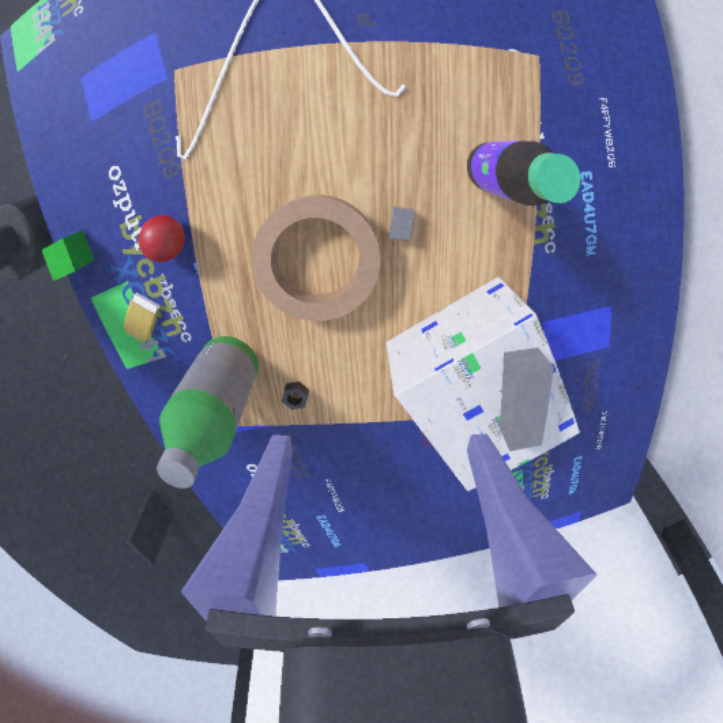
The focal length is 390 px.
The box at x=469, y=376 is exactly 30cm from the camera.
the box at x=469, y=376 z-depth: 30cm.
